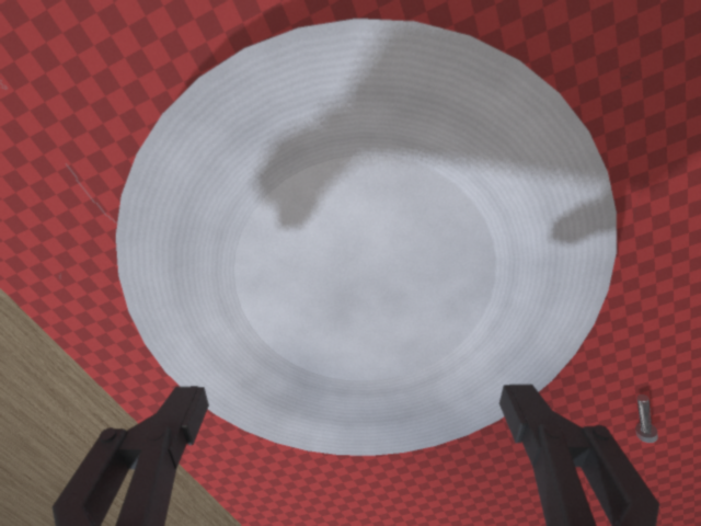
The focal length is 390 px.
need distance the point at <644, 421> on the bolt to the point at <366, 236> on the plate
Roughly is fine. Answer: ~9 inches.
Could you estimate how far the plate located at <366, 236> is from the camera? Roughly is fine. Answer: ~7 inches.
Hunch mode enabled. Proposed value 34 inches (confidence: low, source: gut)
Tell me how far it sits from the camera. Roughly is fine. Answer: ~7 inches.
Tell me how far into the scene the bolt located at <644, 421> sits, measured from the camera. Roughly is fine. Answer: ~10 inches.
